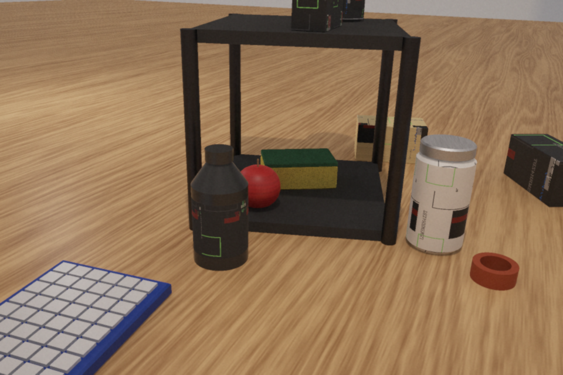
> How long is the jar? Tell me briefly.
The true length of the jar, not its pixel size, is 13.8 centimeters.
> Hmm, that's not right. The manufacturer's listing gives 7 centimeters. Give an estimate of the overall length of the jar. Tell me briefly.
Along its longest axis, the jar measures 7 centimeters.
